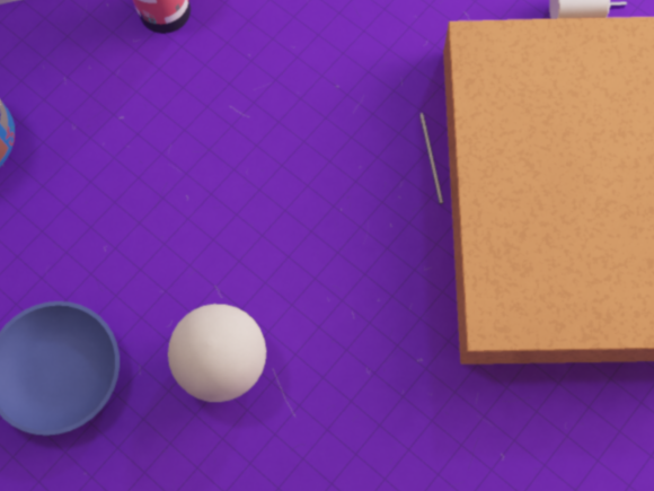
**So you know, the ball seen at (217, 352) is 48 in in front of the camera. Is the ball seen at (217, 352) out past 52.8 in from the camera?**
no

